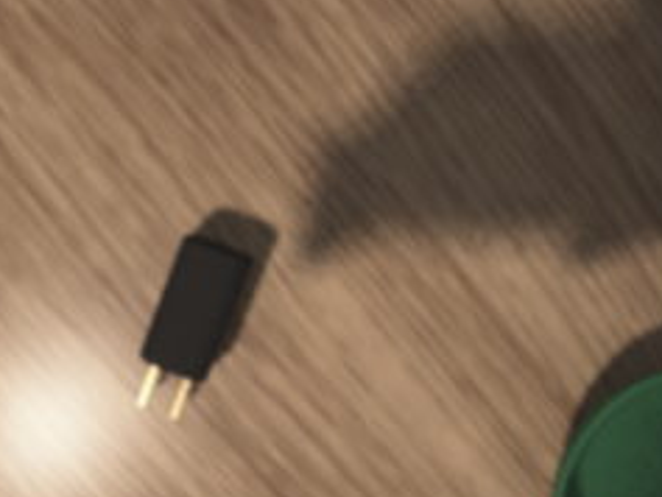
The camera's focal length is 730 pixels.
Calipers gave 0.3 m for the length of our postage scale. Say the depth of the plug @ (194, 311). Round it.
0.24 m
